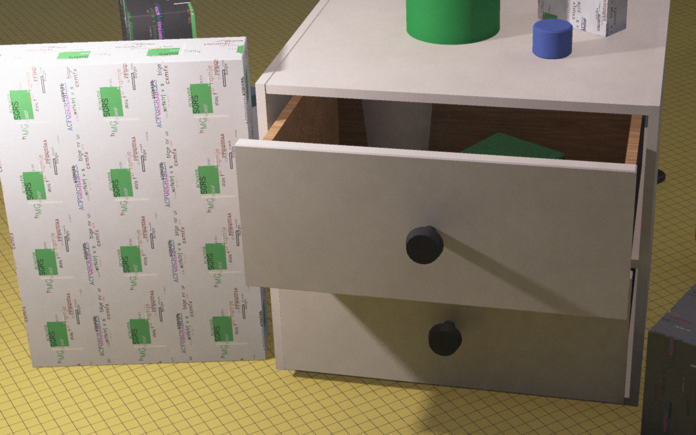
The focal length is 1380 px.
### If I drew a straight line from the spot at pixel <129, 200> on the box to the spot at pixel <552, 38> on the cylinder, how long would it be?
374 mm

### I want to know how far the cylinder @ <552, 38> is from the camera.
1107 mm

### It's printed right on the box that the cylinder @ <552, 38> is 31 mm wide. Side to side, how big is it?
31 mm

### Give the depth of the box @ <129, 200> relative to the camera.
1147 mm

